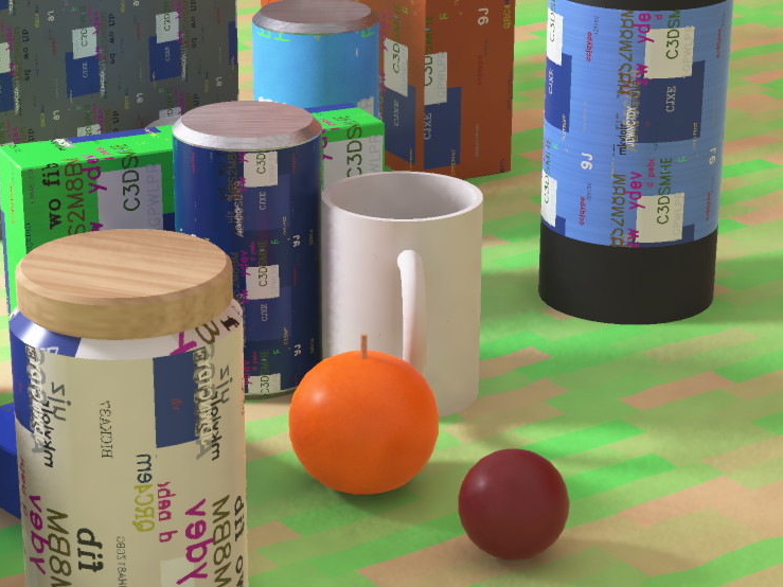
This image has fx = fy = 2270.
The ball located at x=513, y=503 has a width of 0.042 metres.
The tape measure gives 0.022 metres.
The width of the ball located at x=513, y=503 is 0.022 metres.
